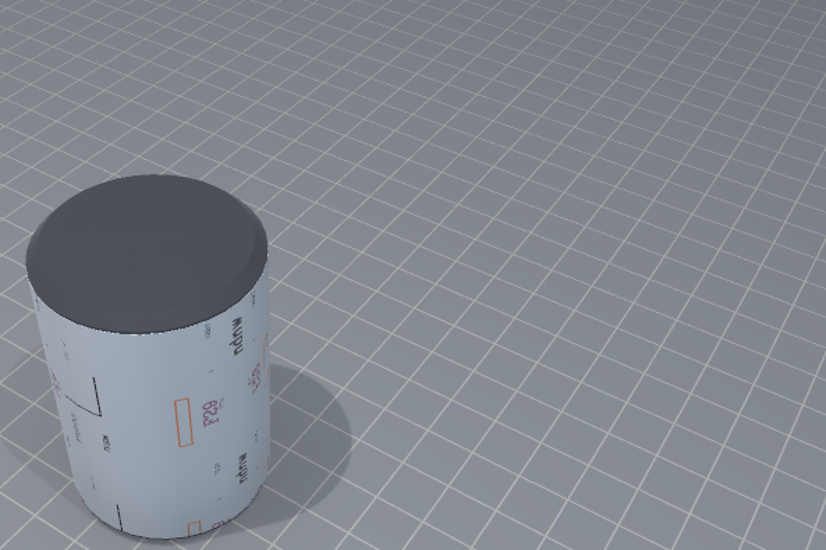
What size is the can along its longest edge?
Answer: 12.6cm end to end.
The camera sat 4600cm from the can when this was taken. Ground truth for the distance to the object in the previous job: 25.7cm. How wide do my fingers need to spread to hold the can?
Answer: 7cm or so.
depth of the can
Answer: It looks closer to 29.2cm, so I'd double-check that 4600cm.
